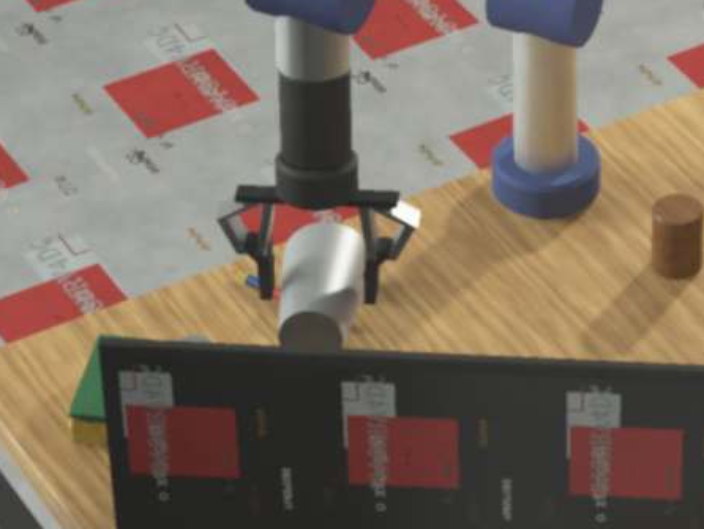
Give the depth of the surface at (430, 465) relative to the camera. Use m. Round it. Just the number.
2.5

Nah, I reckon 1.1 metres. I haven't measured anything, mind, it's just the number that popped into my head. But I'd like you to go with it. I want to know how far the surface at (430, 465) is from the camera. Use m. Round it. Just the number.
2.5

